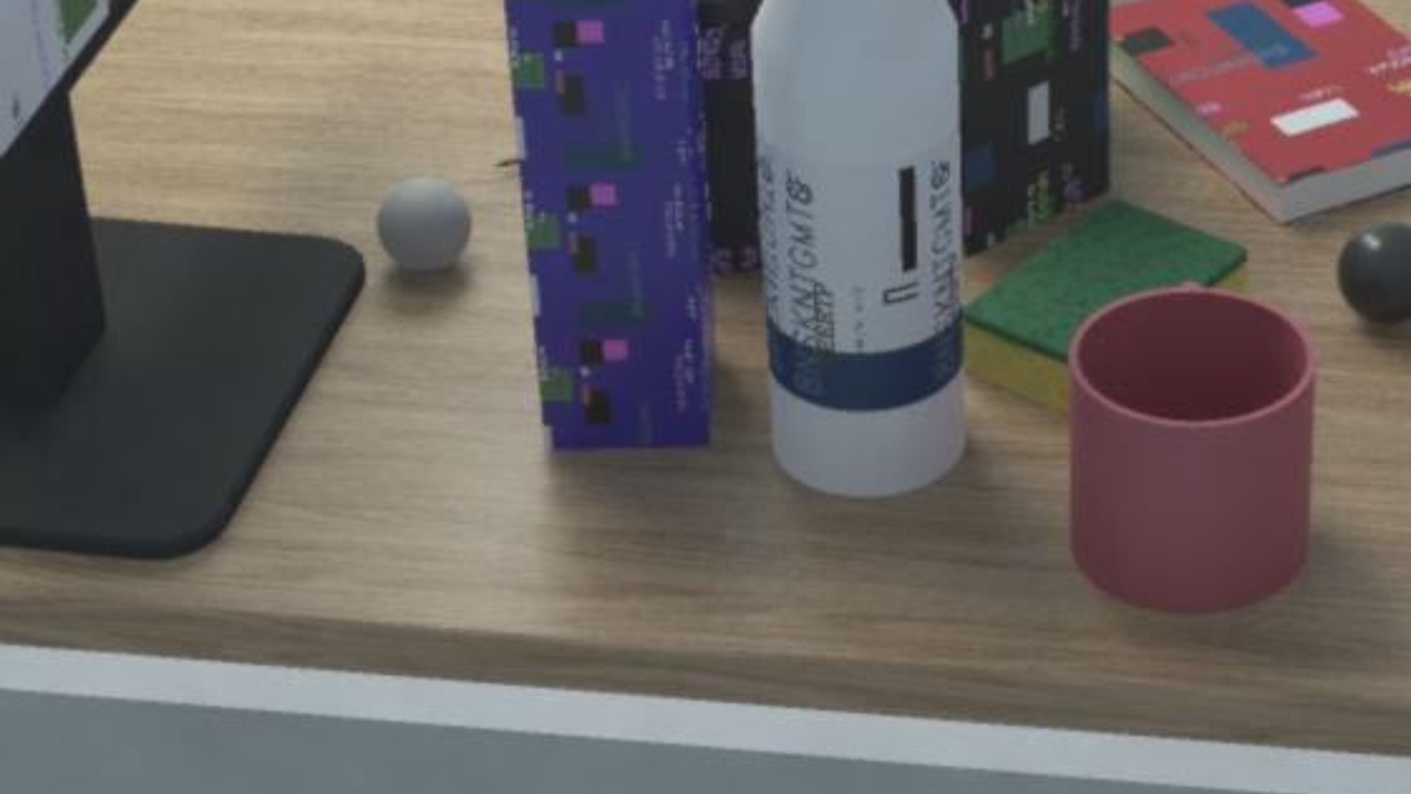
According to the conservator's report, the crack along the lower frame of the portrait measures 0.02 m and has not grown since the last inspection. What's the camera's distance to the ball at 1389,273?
1.55 m
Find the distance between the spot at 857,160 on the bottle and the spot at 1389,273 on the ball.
0.26 m
